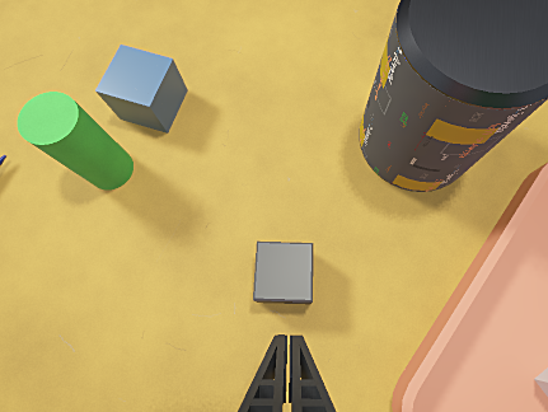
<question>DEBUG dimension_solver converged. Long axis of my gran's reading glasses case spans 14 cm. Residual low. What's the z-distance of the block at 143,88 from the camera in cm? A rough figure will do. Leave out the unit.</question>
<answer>23</answer>
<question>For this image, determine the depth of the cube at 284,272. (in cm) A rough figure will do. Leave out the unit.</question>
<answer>20</answer>
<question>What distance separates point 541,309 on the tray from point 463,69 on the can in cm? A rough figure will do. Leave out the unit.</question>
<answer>16</answer>
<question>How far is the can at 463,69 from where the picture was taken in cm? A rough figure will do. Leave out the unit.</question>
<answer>14</answer>
